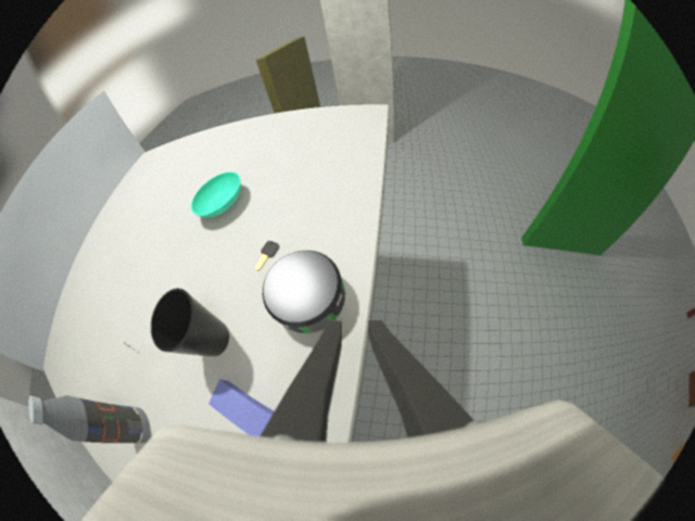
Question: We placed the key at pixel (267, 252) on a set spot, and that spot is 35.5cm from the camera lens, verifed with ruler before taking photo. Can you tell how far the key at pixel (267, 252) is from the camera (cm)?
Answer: 35.5cm

